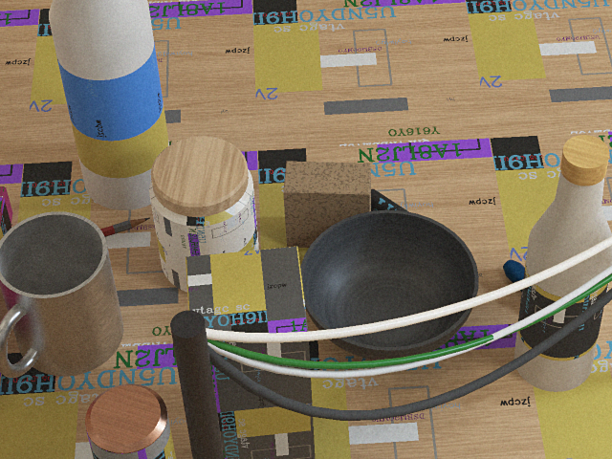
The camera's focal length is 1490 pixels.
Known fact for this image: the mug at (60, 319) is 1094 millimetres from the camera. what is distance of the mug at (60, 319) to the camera 1094 millimetres
